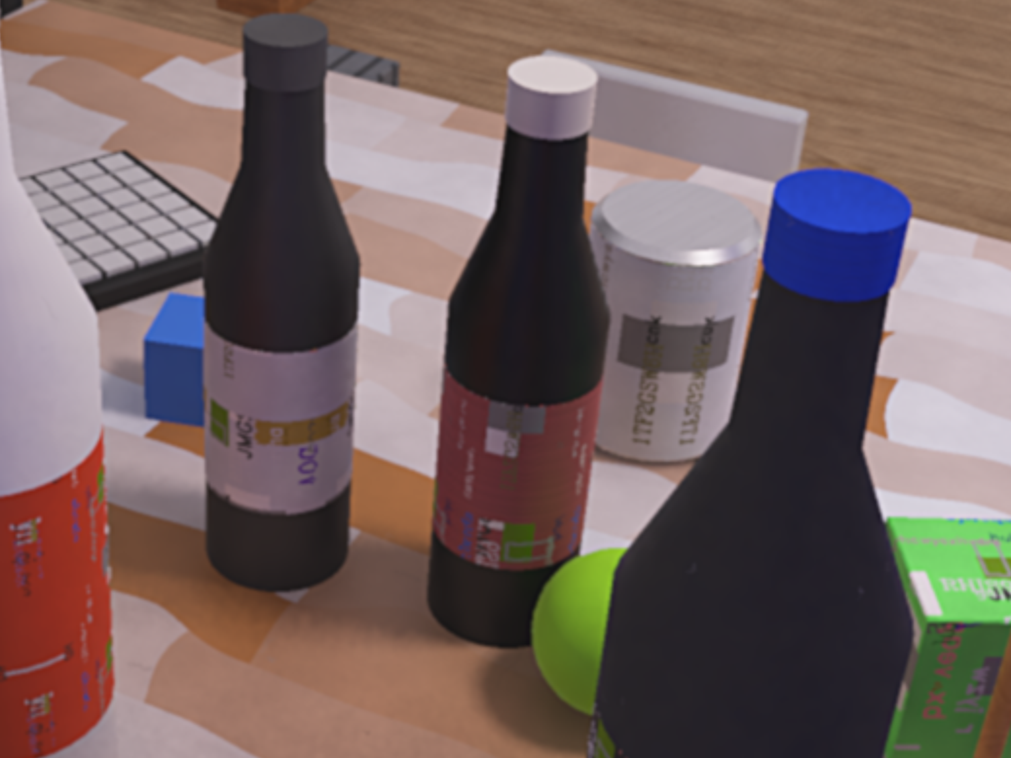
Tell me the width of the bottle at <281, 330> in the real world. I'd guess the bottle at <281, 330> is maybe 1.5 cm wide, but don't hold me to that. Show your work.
Depth ≈ 69.8 cm
Opposite edges: (203, 303), (357, 303)
Apparent span = 357 − 203 = 154 px
Focal length ≈ 1860 px
True span = depth × apparent span ÷ focal length = 69.8 × 154 ÷ 1860 = 5.8 cm
